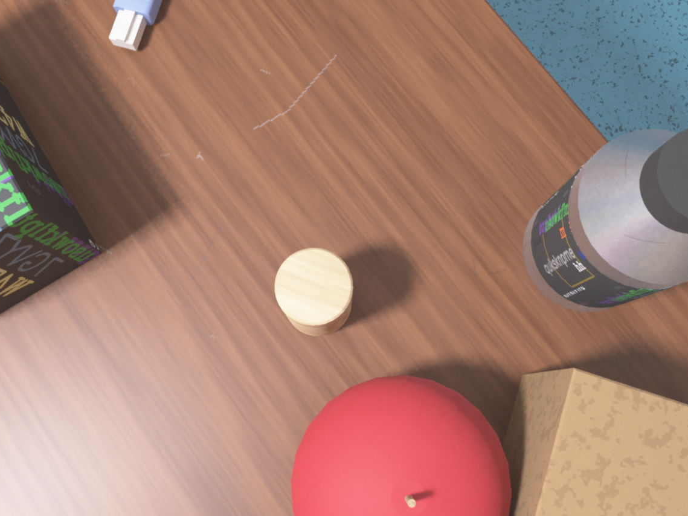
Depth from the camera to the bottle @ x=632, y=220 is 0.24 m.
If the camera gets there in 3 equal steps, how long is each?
That would be 0.08 m.

